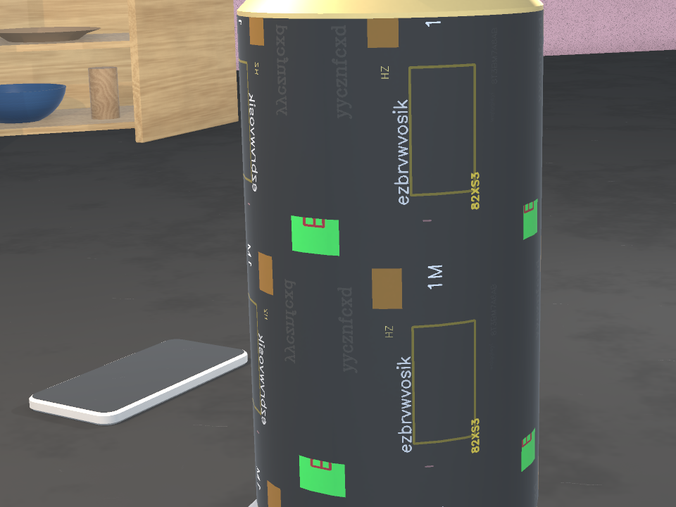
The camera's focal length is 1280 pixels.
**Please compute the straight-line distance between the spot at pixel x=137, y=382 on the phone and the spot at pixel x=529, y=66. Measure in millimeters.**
Just about 612 mm.

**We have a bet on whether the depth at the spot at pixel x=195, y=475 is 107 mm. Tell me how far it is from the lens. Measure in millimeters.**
It's about 703 mm away.

